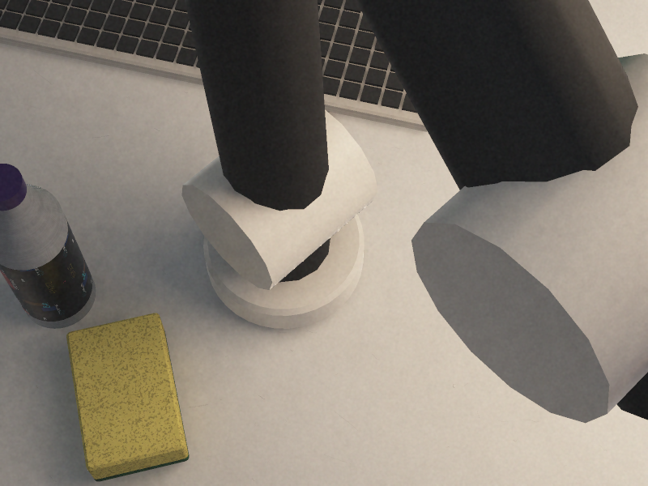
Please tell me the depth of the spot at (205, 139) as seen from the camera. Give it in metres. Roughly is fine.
1.01 meters.
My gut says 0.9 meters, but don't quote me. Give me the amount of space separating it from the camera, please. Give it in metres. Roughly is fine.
1.01 meters.
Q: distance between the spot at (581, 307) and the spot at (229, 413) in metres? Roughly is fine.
0.54 meters.
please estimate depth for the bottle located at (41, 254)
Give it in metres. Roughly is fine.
0.82 meters.
